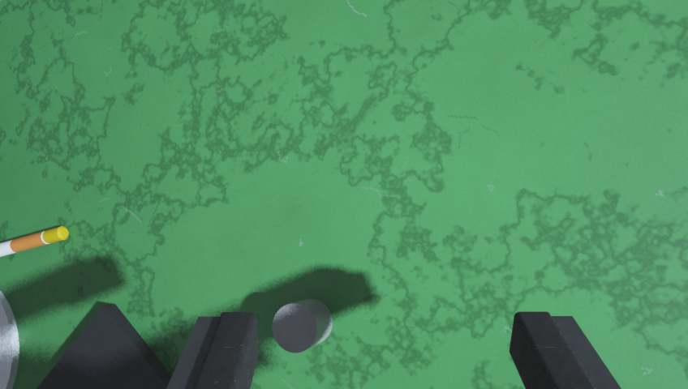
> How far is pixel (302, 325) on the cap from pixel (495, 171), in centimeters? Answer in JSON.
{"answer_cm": 10}
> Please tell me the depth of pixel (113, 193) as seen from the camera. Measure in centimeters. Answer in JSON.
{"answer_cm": 26}
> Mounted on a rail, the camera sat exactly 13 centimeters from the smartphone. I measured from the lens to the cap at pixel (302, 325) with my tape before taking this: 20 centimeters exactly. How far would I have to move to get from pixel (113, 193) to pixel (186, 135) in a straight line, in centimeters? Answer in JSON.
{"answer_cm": 5}
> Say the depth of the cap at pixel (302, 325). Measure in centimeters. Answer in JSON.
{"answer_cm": 20}
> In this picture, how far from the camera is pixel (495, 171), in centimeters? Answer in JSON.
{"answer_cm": 20}
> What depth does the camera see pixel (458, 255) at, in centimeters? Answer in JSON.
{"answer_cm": 20}
